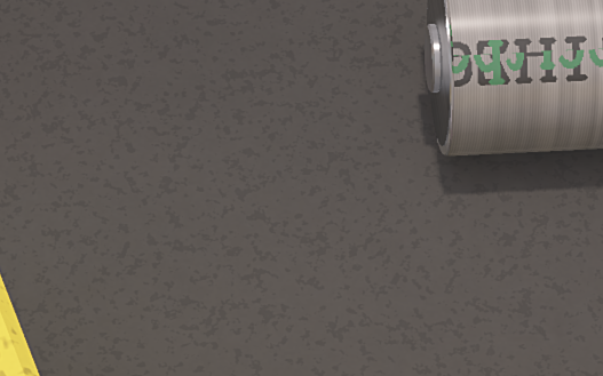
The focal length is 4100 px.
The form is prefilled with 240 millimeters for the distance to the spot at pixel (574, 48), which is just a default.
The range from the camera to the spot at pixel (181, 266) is 533 millimeters.
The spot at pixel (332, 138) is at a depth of 548 millimeters.
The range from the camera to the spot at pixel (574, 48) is 529 millimeters.
